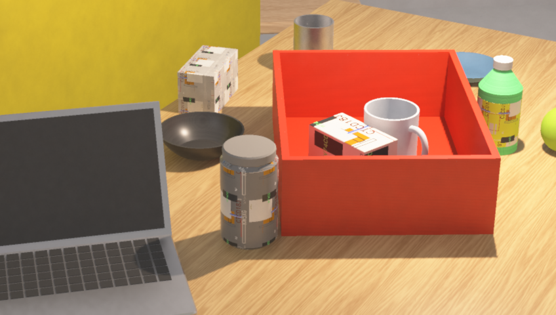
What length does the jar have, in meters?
0.16

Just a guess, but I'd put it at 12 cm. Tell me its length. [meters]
0.16

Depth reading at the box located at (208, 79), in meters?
2.11

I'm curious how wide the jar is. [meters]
0.08

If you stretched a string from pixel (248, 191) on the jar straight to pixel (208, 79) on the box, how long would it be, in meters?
0.45

